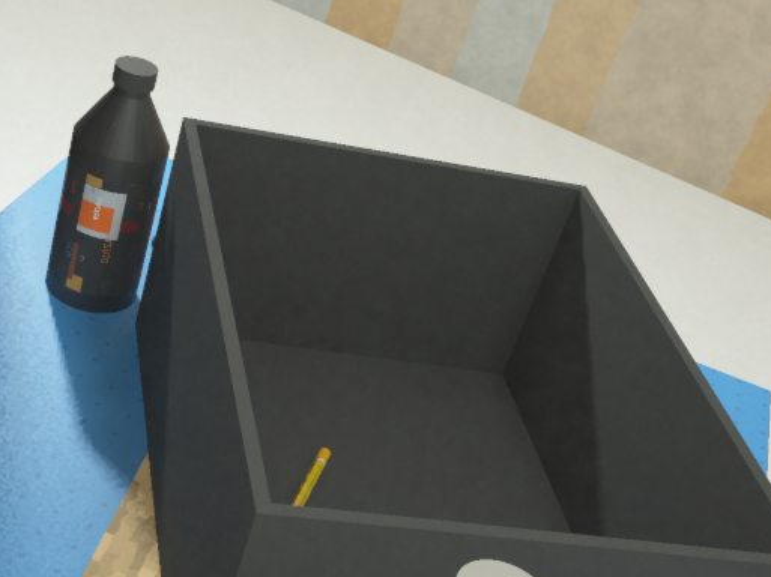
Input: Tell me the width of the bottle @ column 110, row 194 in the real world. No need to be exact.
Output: 7 centimetres
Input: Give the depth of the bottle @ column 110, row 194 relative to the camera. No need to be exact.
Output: 100 centimetres
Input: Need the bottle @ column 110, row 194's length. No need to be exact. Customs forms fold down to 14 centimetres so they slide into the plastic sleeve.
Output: 19 centimetres
